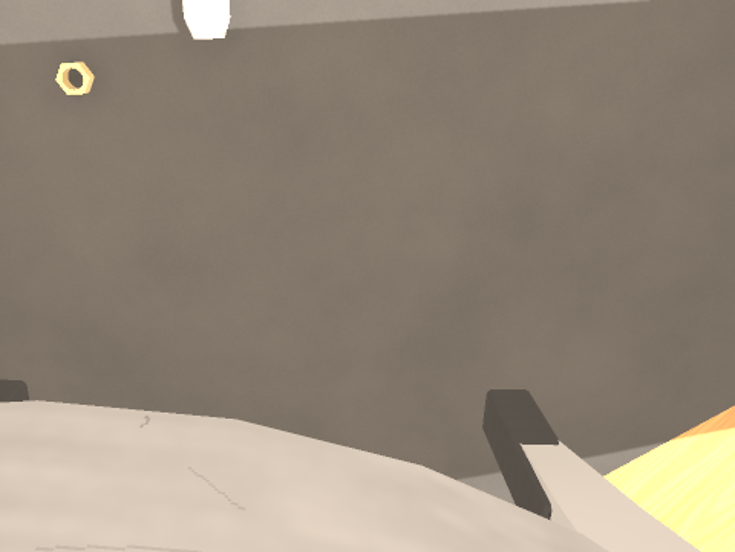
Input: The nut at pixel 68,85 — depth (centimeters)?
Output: 19.4
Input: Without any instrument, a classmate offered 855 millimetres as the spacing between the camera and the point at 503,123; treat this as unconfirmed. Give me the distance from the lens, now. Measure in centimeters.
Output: 21.4
